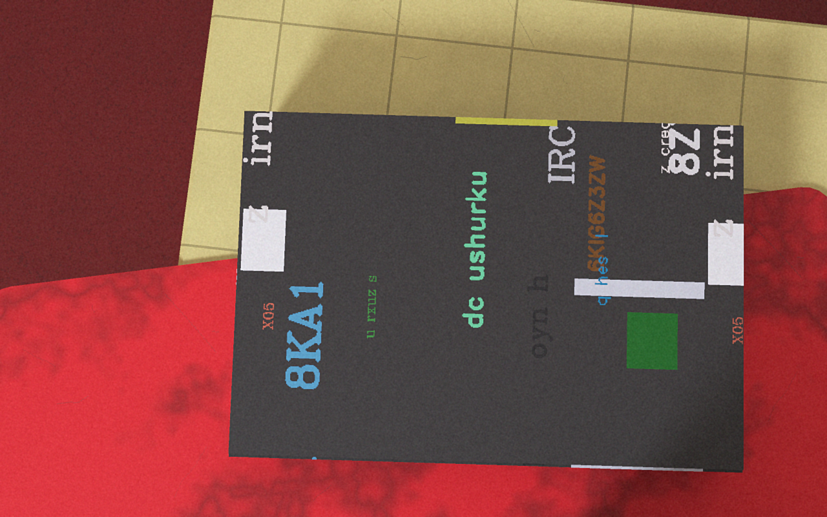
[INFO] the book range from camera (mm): 406
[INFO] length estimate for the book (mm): 183
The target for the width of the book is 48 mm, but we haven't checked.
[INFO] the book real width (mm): 125
